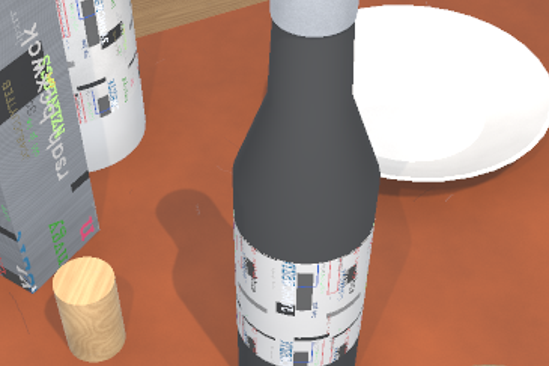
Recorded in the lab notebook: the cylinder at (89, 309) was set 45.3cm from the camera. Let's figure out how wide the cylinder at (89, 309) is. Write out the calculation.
Distance from the camera ≈ 45.3 cm (from the question)
Endpoints: (61, 315), (119, 303)
Span in pixels = √((119 − 61)² + (315 − 303)²) = 59 px
Focal length ≈ 910 px
True span = distance from the camera × span in pixels ÷ focal length = 45.3 × 59 ÷ 910 = 2.9 cm
